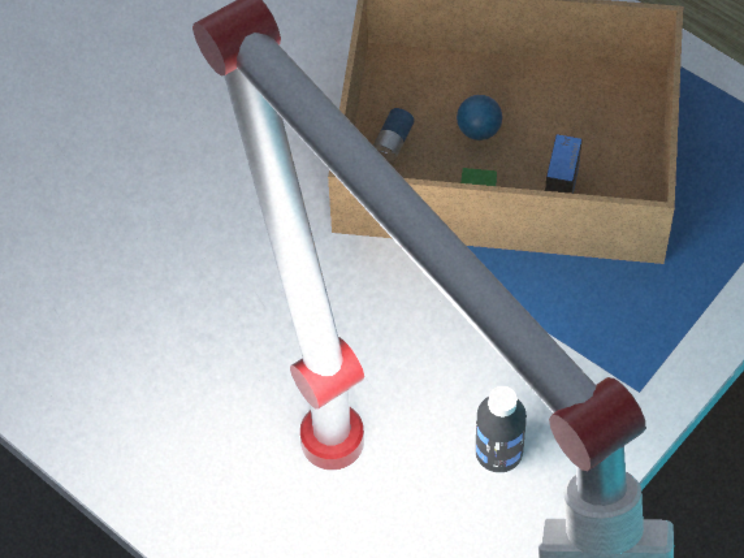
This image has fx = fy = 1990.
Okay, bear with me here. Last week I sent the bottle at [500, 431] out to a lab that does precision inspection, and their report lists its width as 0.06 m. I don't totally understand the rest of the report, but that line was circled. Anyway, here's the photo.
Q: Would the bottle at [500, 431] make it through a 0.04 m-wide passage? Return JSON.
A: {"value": false}
